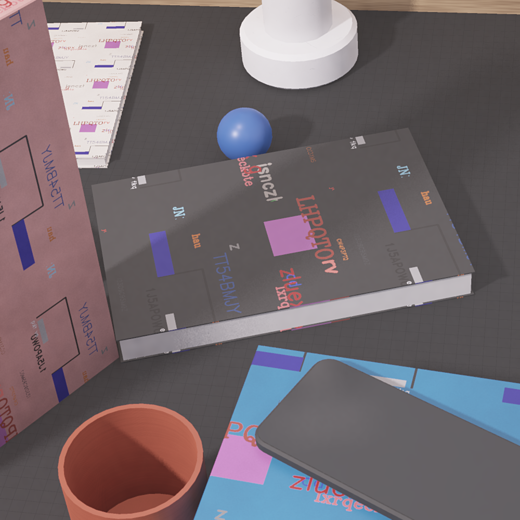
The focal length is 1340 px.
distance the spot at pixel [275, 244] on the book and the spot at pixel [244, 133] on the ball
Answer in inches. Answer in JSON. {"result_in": 4.6}
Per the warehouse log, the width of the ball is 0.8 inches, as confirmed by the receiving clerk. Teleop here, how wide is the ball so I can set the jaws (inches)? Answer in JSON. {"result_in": 0.8}
